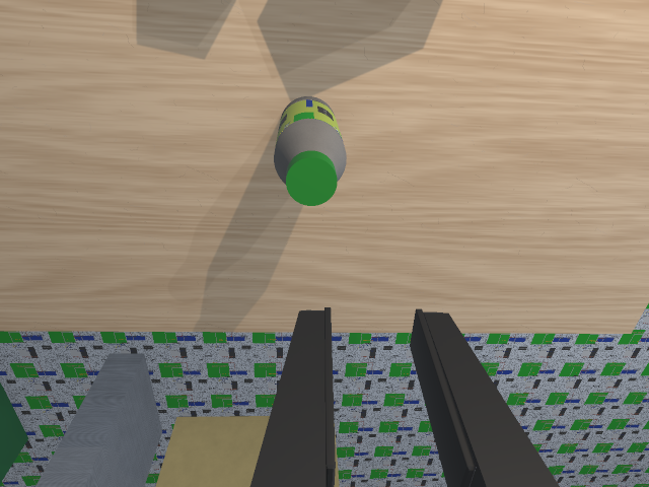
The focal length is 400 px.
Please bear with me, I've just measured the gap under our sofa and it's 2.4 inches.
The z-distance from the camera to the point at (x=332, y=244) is 16.1 inches.
